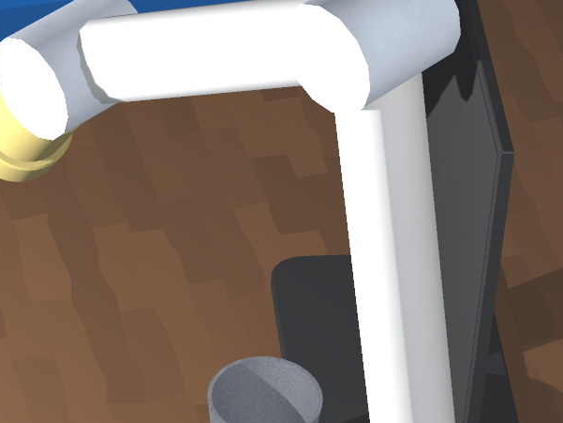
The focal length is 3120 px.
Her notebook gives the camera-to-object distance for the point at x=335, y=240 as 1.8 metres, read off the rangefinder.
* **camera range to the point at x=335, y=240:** 1.8 metres
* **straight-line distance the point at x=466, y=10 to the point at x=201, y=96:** 0.5 metres
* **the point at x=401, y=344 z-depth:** 1.3 metres
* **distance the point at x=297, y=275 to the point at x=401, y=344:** 0.4 metres
